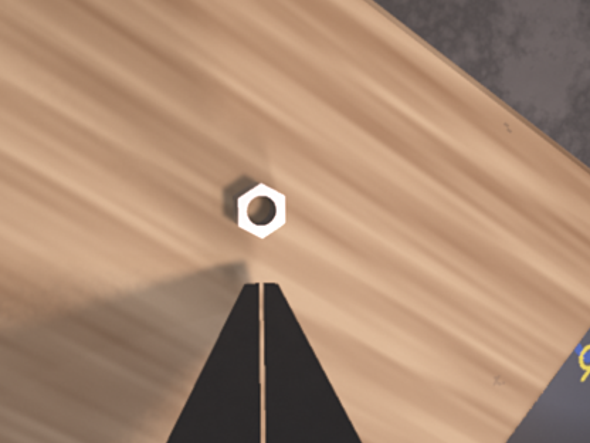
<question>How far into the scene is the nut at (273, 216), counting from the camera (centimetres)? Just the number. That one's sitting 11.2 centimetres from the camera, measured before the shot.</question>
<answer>11.2</answer>
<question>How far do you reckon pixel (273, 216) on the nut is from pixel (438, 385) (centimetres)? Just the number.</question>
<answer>4.3</answer>
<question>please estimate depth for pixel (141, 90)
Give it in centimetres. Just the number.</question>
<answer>10.6</answer>
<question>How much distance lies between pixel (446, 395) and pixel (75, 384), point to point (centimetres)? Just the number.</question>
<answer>6.1</answer>
